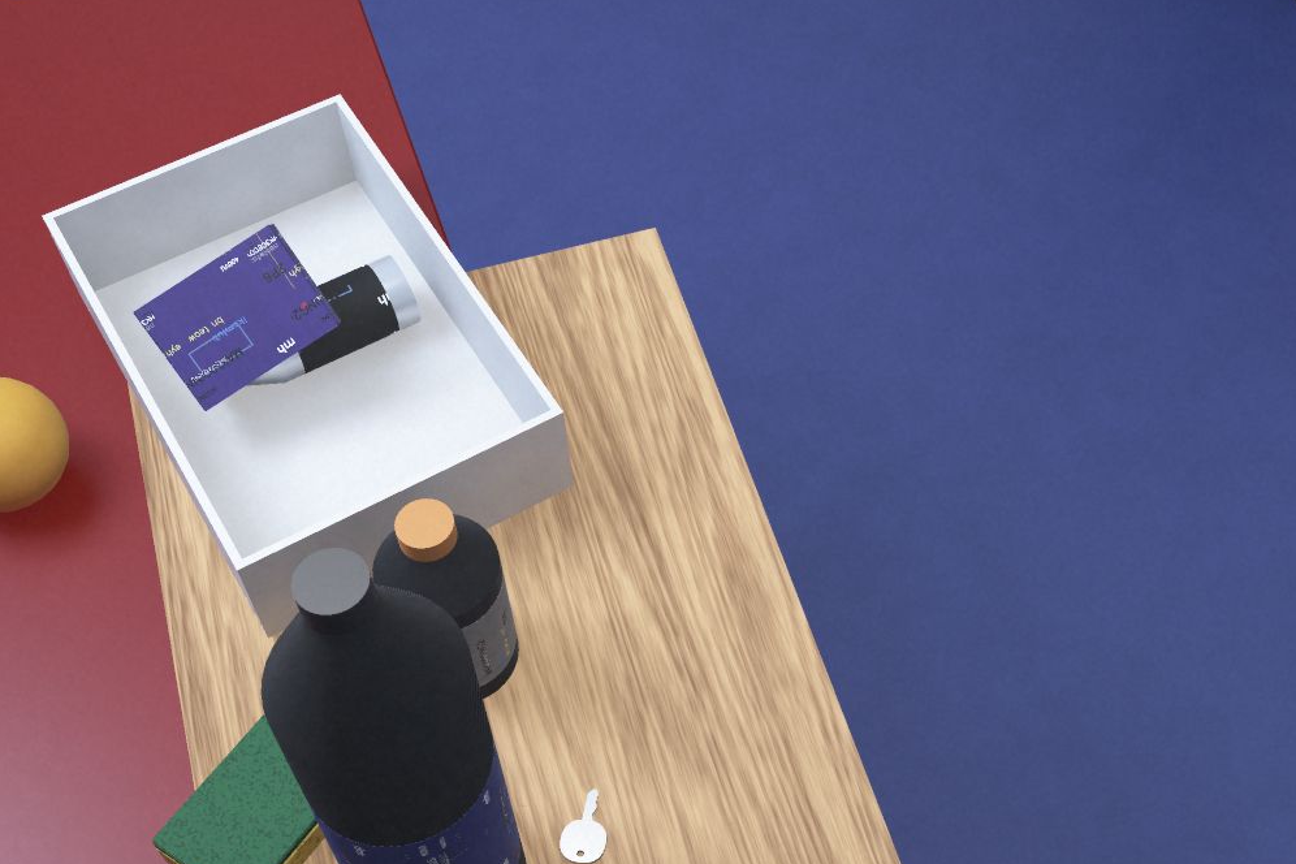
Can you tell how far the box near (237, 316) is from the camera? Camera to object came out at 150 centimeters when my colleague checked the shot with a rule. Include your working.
Depth = 150.0 cm (your figure)
Answer: 150.0 cm
